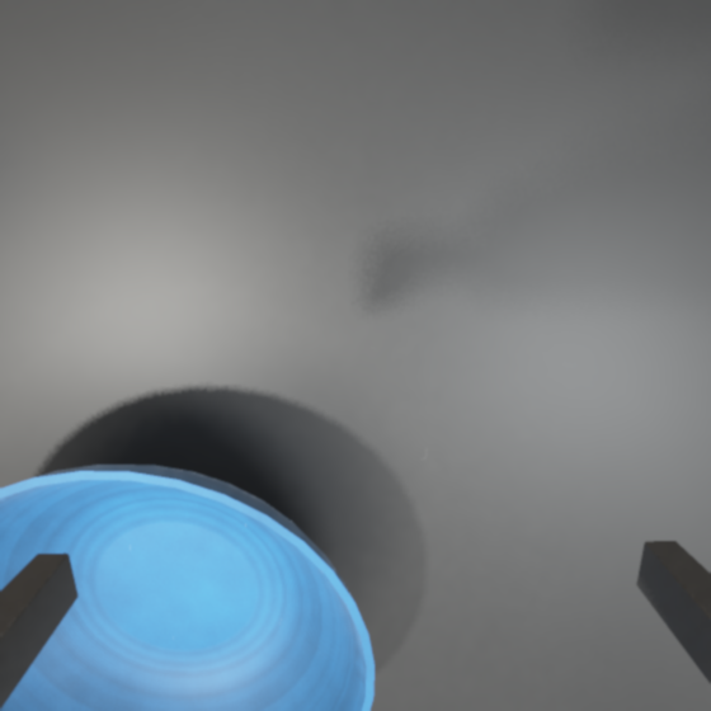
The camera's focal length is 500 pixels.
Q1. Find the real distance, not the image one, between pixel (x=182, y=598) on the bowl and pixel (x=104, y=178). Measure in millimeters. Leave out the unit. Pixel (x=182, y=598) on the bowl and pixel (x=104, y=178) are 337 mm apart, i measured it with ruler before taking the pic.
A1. 337

